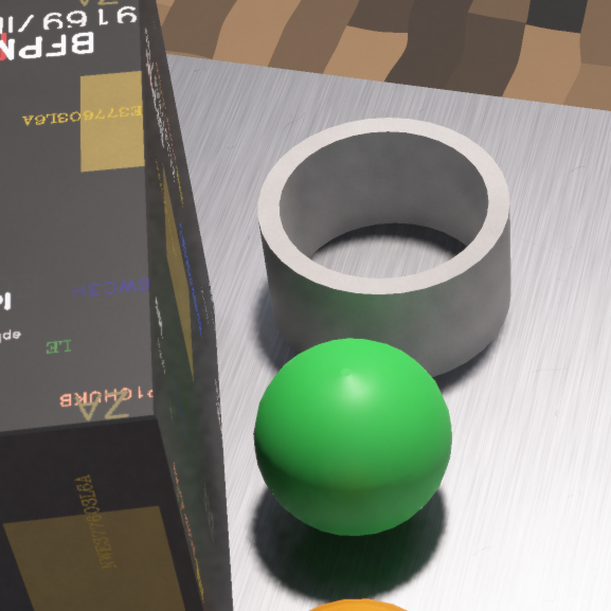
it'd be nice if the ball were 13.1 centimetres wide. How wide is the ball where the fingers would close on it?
Approximately 6.5 centimetres.
